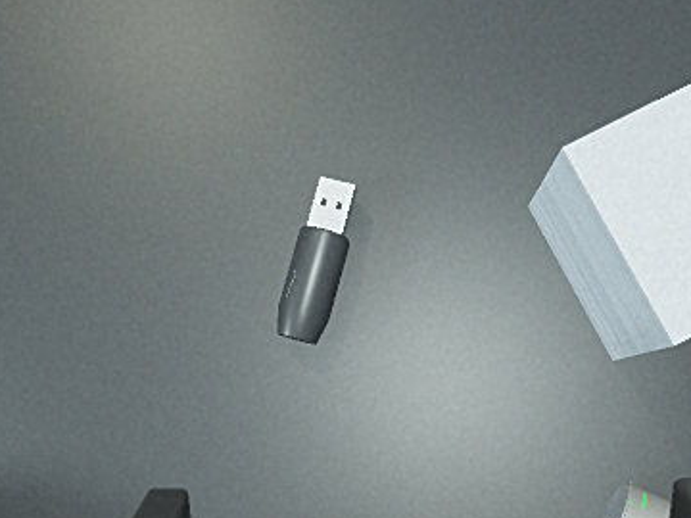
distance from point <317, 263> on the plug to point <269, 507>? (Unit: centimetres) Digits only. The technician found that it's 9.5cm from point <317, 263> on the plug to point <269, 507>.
9.5
